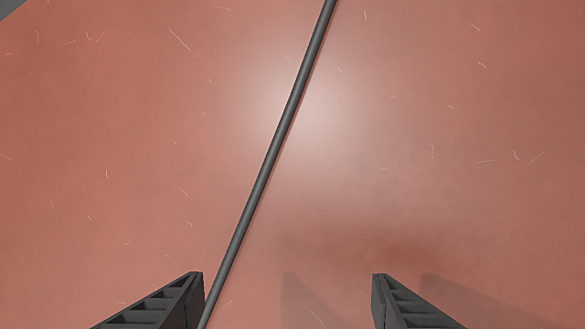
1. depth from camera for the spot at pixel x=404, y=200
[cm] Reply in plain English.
Seen from the camera, the spot at pixel x=404, y=200 lies at a depth of 21 cm.
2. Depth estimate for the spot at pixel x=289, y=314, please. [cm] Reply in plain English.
In camera coordinates, the spot at pixel x=289, y=314 has a depth of 22.7 cm.
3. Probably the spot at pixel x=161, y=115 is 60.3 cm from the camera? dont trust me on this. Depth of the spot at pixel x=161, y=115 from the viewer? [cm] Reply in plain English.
The z-distance from the camera to the spot at pixel x=161, y=115 is 24.3 cm.
